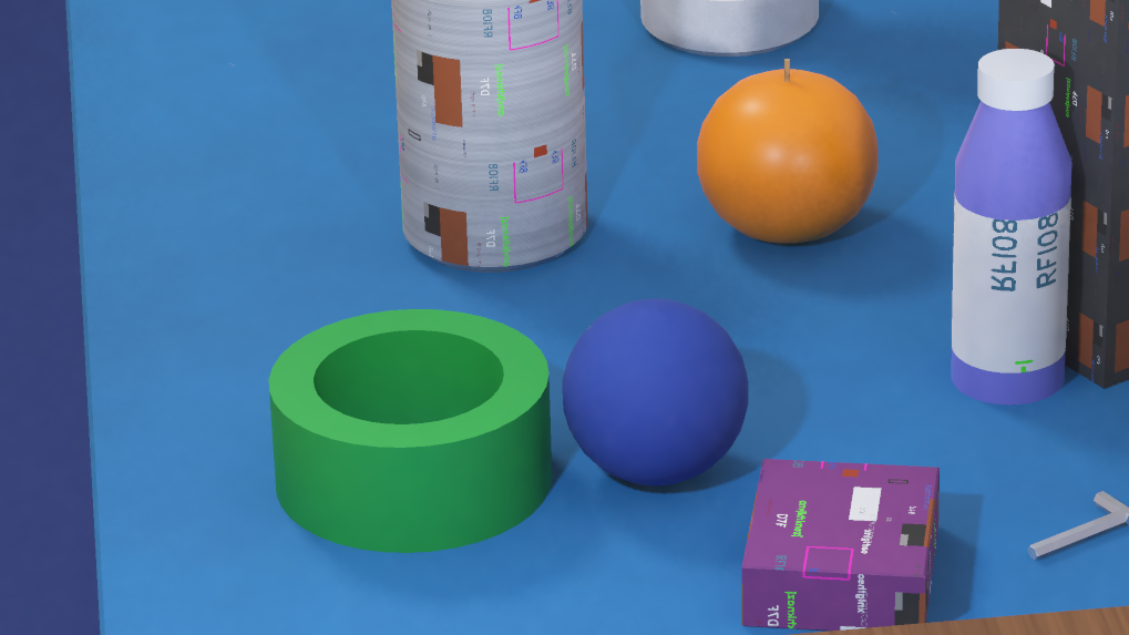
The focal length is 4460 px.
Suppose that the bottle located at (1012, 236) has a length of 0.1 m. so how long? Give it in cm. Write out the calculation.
Physical size ~ 10.0 cm (given)
So the length is 10.0 cm.
